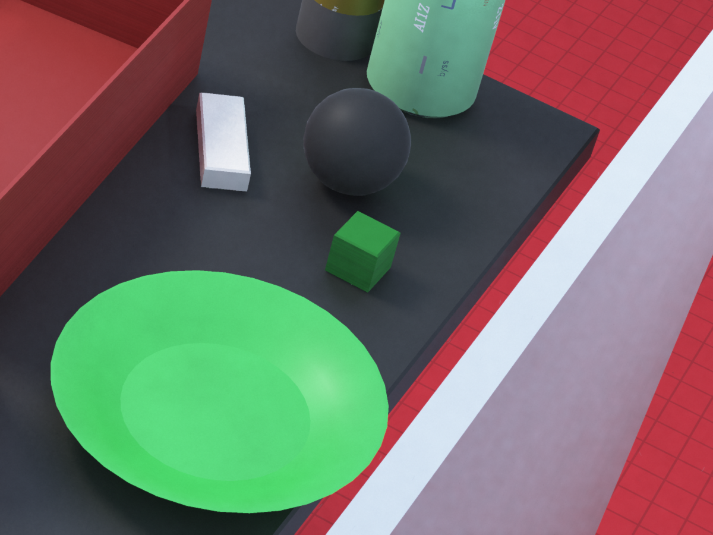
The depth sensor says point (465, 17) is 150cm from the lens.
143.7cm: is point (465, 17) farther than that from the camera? yes
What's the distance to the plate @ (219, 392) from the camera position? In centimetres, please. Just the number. 128.7
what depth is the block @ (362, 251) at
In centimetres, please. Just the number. 137.8
